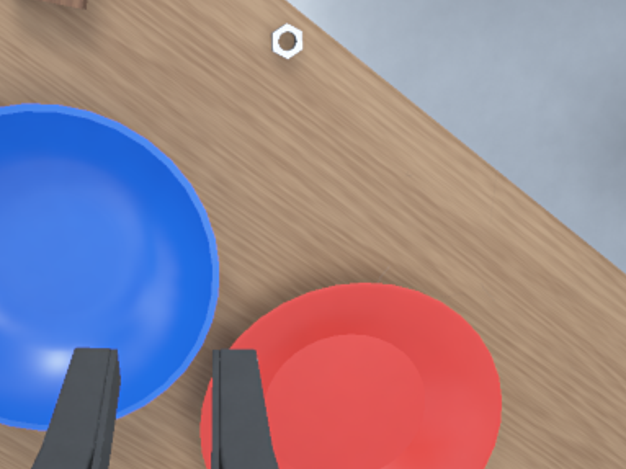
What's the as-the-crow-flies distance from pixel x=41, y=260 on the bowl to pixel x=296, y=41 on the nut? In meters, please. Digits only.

0.156

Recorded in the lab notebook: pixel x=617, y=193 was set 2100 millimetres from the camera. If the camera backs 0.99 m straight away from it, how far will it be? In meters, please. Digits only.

3.09

